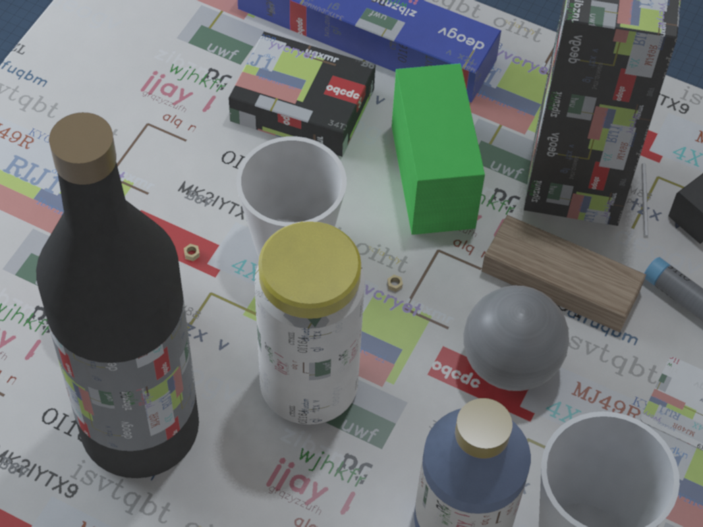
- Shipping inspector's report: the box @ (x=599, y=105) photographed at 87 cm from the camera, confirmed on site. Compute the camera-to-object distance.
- 87 cm
